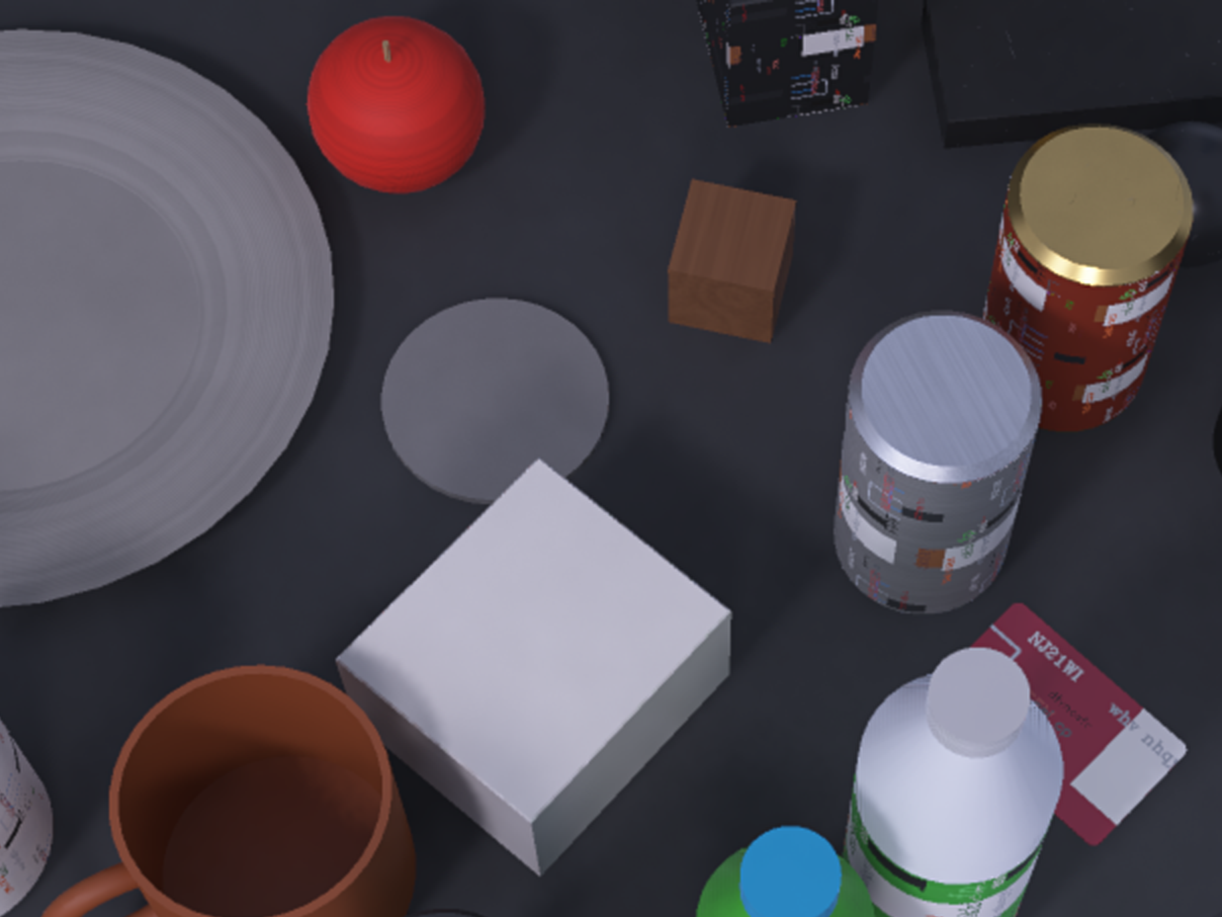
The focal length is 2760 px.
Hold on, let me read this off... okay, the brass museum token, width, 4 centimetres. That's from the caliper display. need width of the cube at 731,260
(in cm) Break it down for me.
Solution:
Depth ≈ 104.3 cm
Edge pixels: (674, 249), (787, 272)
Span in pixels = √((787 - 674)² + (272 - 249)²) = 115 px
Actual span = depth · span in pixels / focal length = 104.3 · 115 / 2760 = 4.3 cm
